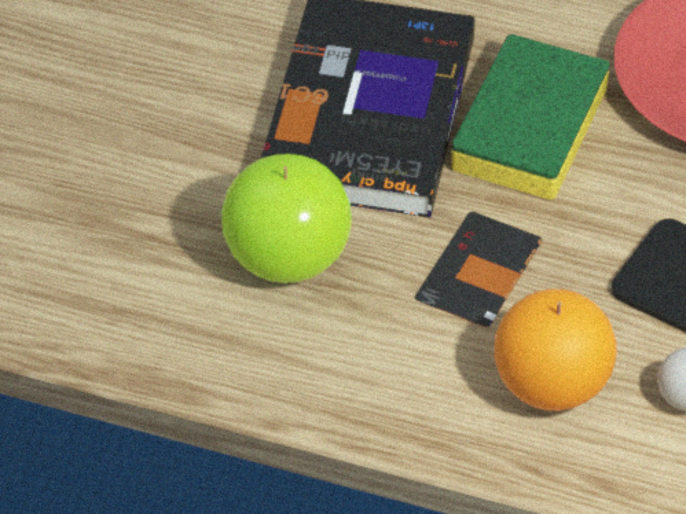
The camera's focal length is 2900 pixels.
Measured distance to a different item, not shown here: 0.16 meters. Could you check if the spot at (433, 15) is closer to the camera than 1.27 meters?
no
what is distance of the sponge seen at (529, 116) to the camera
1.95 meters
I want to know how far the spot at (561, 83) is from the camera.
1.97 meters
